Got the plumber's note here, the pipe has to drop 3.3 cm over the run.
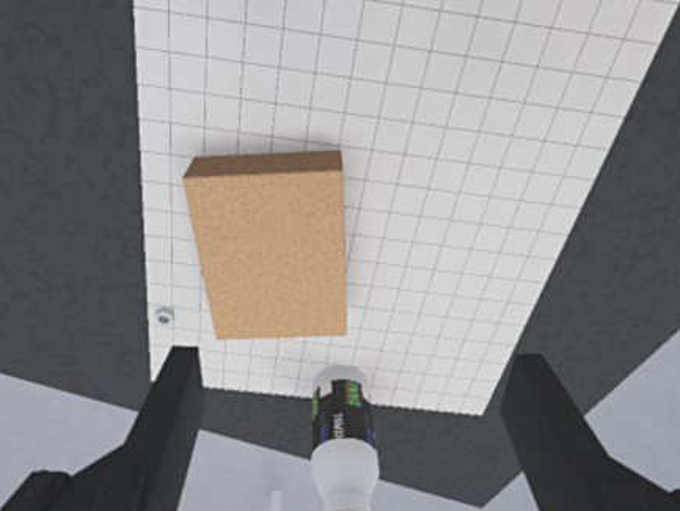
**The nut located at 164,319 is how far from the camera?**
I'd say 35.9 cm.

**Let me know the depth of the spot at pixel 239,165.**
Roughly 27.5 cm from the viewpoint.

